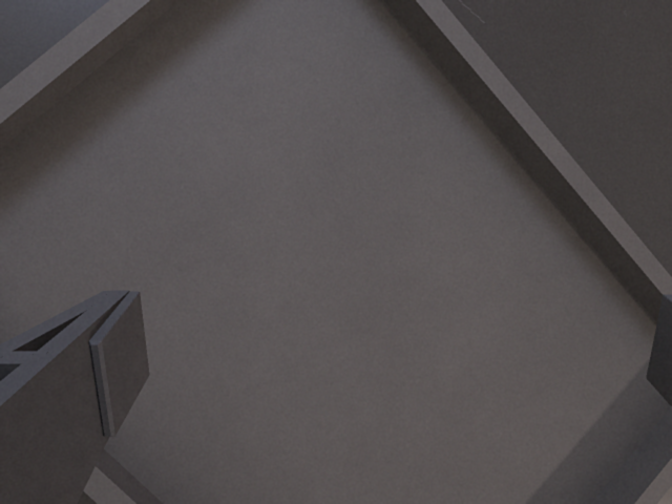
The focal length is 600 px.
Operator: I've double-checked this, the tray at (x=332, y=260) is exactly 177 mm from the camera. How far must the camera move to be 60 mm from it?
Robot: 117 mm.
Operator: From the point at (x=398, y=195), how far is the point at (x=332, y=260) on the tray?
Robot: Approx. 28 mm.
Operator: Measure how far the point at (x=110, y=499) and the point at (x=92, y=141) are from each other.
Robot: Approx. 93 mm.
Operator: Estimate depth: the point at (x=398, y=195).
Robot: Approx. 182 mm.
